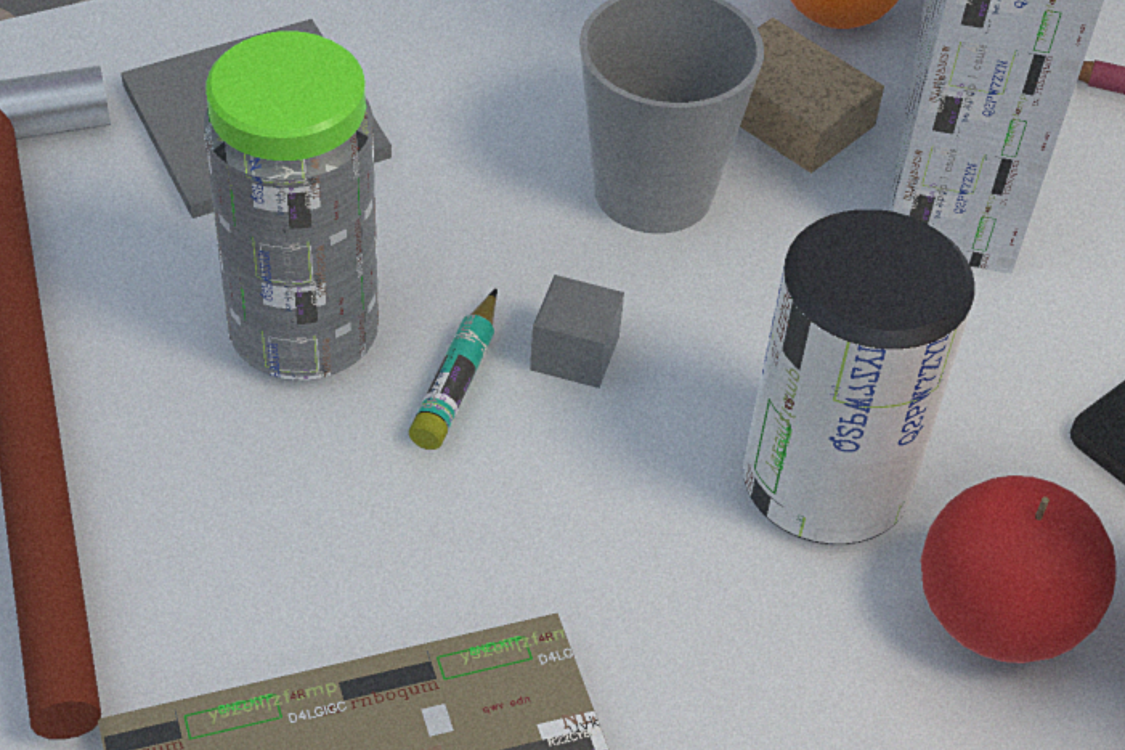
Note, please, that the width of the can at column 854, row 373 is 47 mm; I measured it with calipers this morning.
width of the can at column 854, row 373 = 47 mm.
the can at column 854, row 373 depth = 502 mm.
